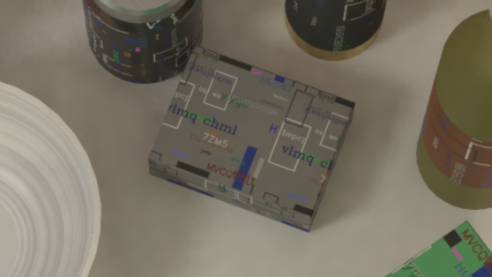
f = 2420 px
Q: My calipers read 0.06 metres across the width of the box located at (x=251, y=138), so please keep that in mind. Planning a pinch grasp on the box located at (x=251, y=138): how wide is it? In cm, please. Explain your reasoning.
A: True size = 6.0 cm (as stated)
So the width is 6.0 cm.
